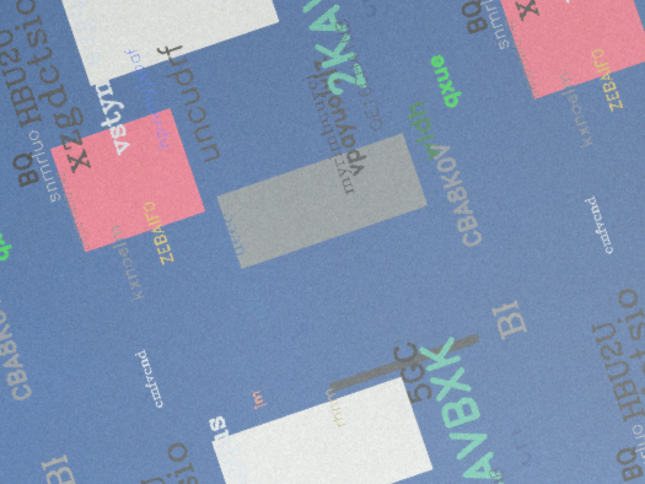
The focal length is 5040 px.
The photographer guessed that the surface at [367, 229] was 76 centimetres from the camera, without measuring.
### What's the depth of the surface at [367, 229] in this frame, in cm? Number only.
67.4

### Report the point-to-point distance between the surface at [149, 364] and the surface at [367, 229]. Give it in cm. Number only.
3.4

